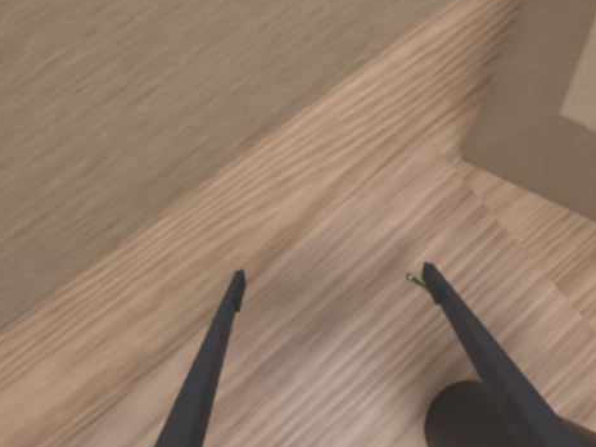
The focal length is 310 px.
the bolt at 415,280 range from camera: 19 cm
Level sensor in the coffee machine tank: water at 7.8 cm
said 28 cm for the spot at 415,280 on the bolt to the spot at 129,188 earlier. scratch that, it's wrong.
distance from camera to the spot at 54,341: 18 cm
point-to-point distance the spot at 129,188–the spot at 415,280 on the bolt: 103.7 cm
